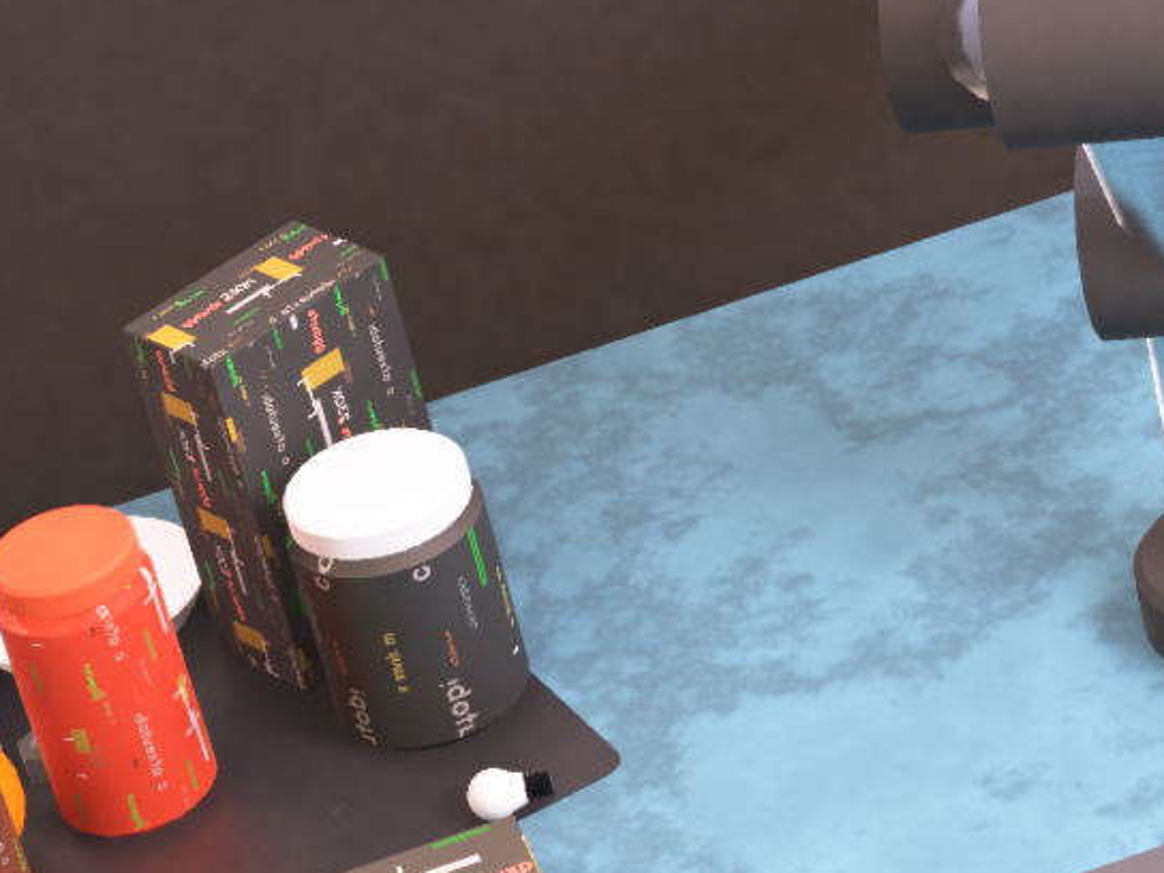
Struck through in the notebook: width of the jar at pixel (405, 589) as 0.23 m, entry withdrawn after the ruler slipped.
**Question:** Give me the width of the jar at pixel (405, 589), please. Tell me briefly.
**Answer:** About 0.08 m.

